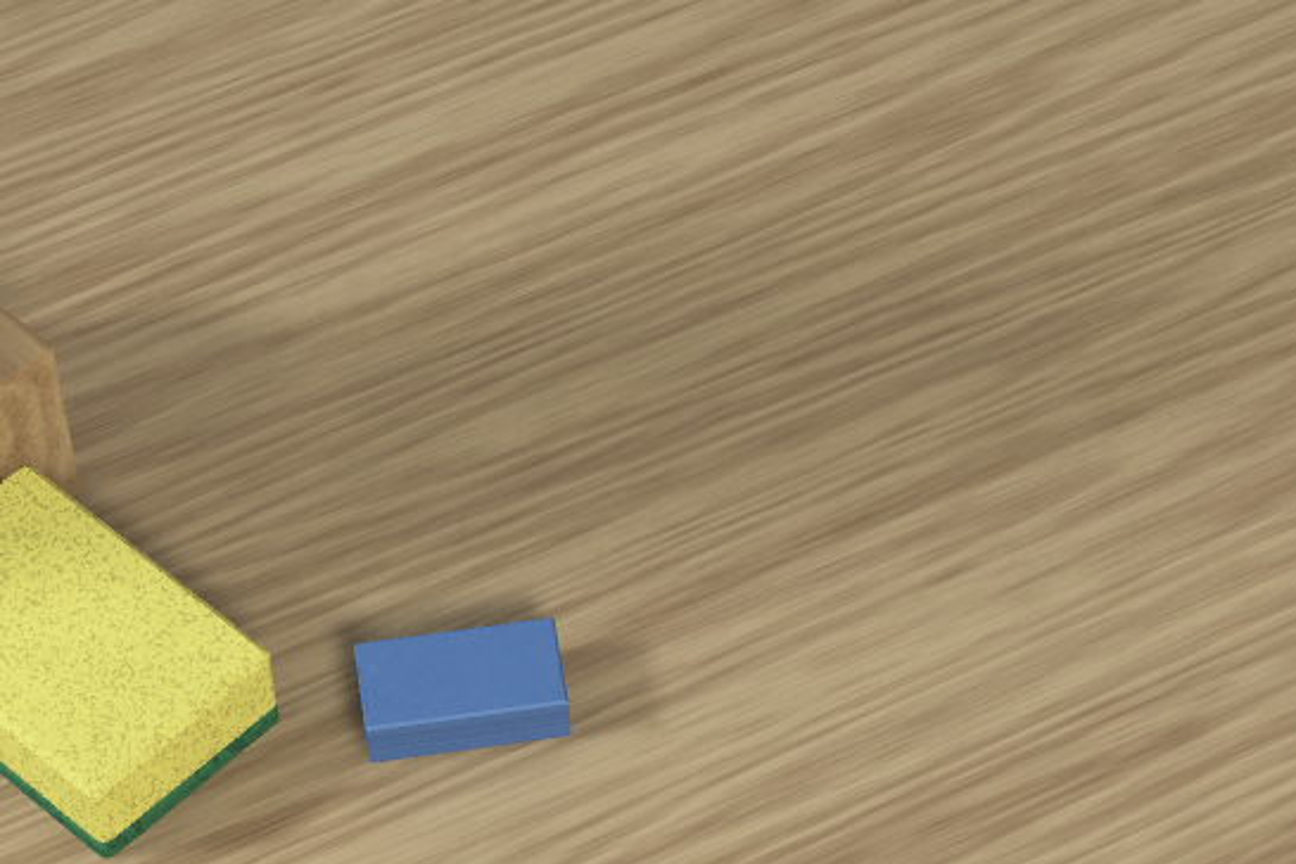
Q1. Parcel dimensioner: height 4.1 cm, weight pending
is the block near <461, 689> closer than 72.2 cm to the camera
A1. no

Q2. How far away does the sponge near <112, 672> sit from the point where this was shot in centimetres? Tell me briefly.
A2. About 113.5 cm from the camera.

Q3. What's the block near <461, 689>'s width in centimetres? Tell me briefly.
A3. 3 cm or so.

